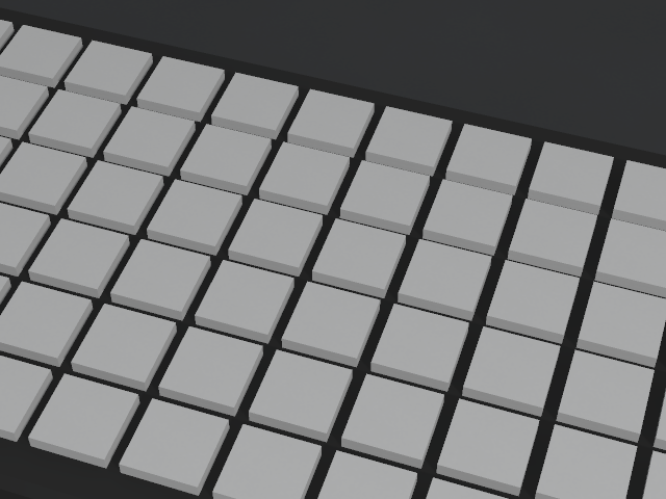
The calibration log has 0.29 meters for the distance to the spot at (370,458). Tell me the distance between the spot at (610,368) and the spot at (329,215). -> 0.077 meters
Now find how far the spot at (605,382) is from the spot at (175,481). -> 0.093 meters
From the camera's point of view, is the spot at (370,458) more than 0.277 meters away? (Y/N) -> Y.
